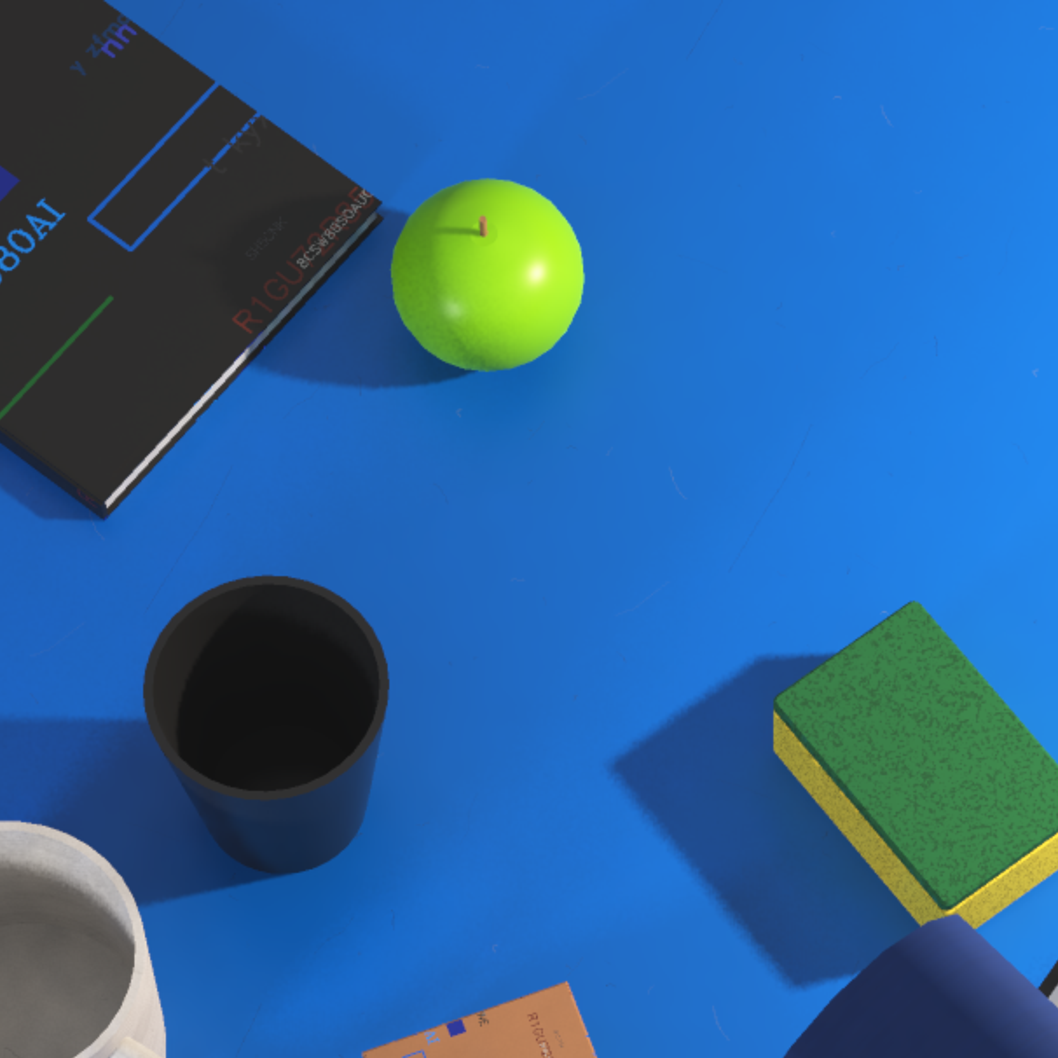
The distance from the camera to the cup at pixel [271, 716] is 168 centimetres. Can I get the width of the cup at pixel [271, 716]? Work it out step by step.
Depth = 168.0 cm (as stated)
Endpoints: (143, 697), (378, 744)
Size in the image = sqrt((378 - 143)**2 + (744 - 697)**2) = 240 px
Focal length ~ 7090 px
Actual size = depth * size in the image / focal length = 168.0 * 240 / 7090 = 5.7 cm
